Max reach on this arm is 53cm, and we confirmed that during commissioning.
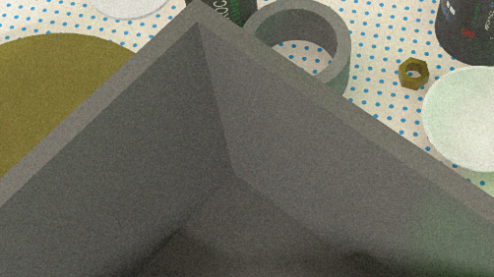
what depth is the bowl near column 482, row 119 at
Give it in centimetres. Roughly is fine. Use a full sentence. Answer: The camera is separated from the bowl near column 482, row 119 by 67cm.
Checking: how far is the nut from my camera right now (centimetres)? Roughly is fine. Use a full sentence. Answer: Relative to the camera, the nut sits at a depth of 69cm.
